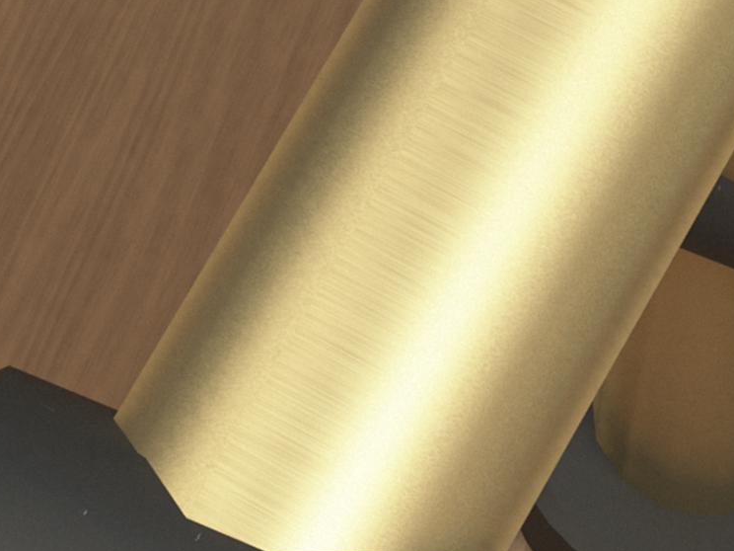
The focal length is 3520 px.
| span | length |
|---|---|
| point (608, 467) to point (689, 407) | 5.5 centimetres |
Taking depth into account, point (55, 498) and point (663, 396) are 34.1 centimetres apart.
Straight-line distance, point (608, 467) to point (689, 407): 5.5 centimetres.
